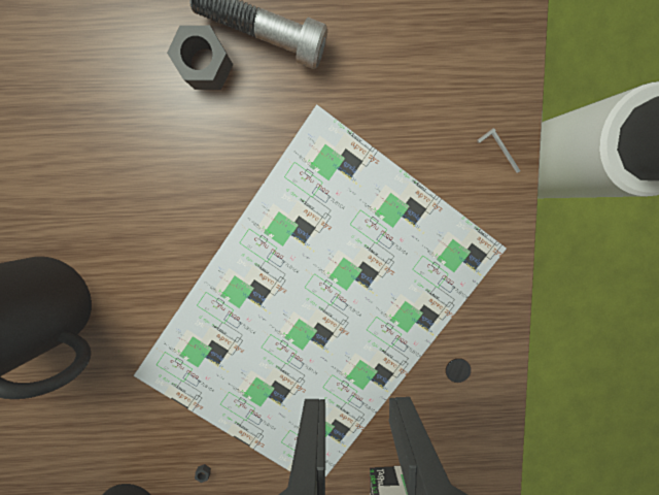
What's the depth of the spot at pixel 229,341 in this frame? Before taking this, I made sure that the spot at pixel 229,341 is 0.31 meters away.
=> 0.31 meters
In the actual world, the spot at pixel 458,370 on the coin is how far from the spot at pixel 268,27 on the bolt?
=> approx. 0.355 meters
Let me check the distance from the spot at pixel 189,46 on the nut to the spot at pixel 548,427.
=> approx. 1.398 meters
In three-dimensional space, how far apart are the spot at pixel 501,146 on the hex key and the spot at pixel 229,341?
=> approx. 0.318 meters
